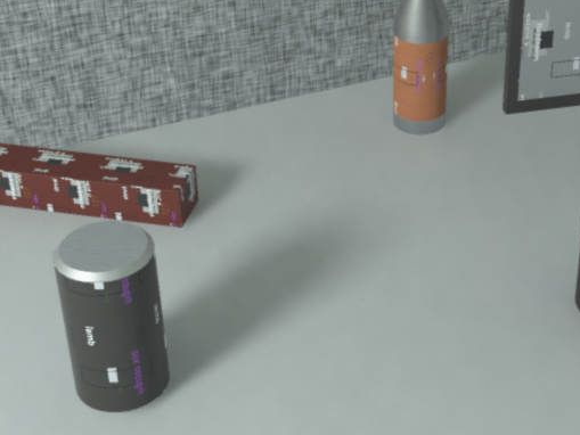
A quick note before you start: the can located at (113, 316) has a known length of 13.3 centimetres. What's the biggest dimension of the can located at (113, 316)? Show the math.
Real size ≈ 13.3 cm (from the question)
No estimate is needed, so the answer is 13.3 cm.
